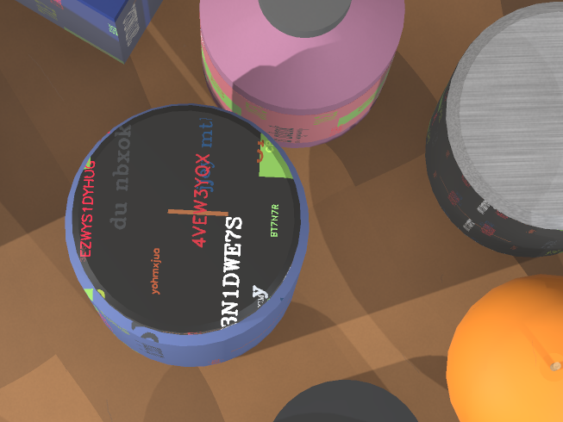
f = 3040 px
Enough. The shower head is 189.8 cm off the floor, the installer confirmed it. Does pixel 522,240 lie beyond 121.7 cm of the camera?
no
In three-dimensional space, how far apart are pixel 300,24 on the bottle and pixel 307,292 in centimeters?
16.3 cm
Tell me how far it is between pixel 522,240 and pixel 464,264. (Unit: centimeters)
6.1 cm
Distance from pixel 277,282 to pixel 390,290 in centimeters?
15.8 cm
